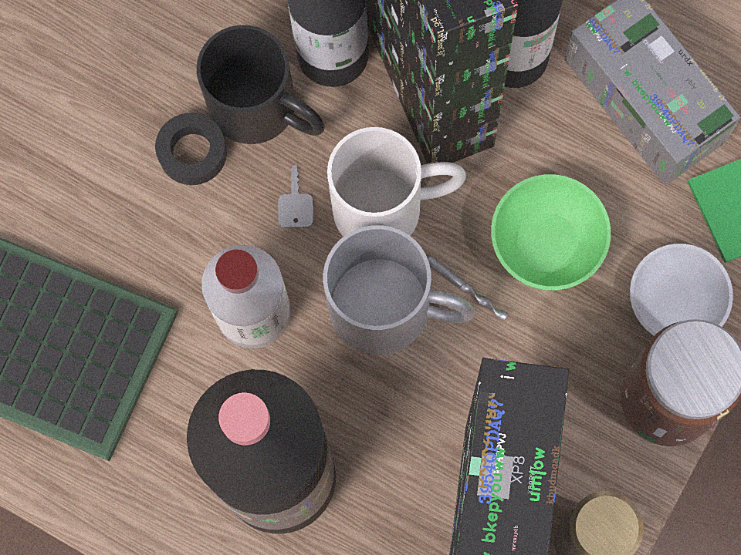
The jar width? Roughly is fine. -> 7cm
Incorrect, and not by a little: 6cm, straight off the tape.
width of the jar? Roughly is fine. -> 6cm
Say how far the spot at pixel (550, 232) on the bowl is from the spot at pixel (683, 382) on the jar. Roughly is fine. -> 18cm
